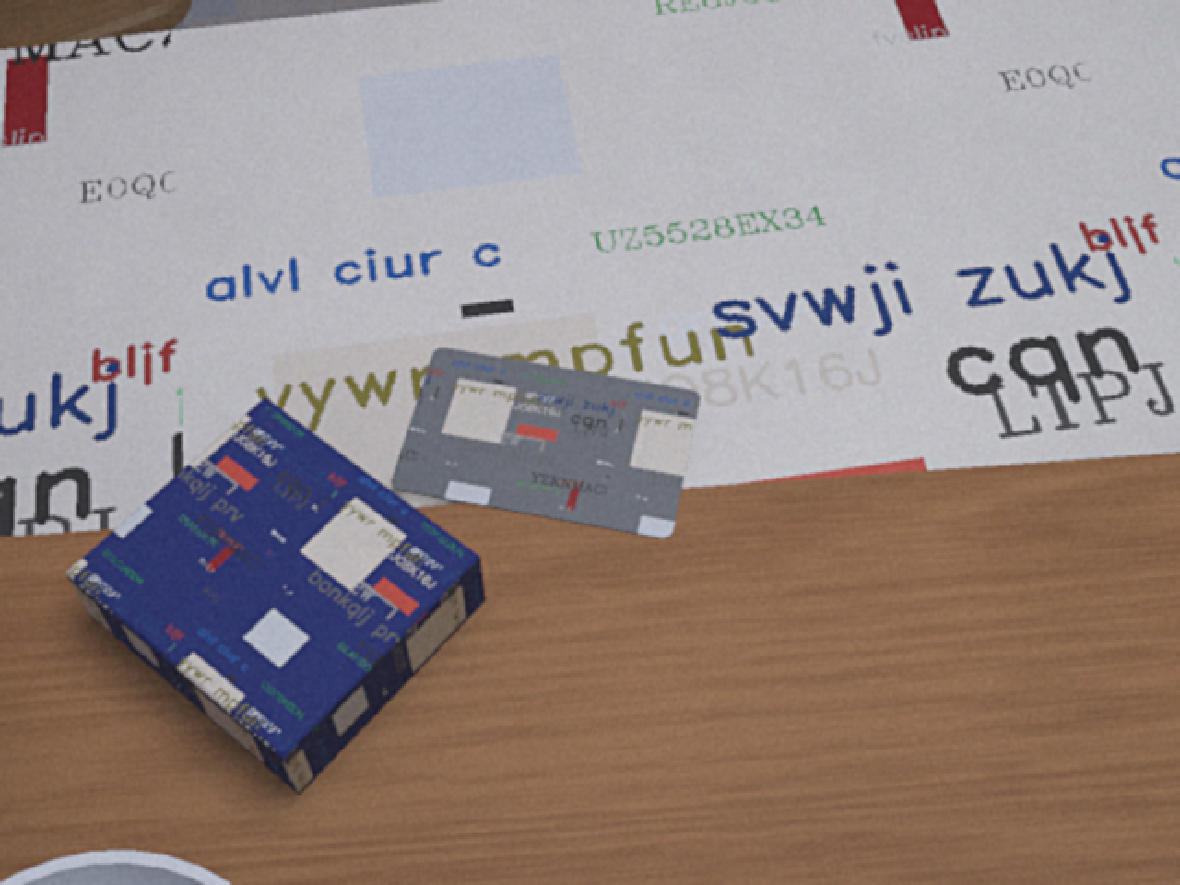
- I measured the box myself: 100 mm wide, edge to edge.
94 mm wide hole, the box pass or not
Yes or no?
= No.
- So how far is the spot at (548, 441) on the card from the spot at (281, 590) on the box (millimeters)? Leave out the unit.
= 115
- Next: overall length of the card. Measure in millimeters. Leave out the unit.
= 98
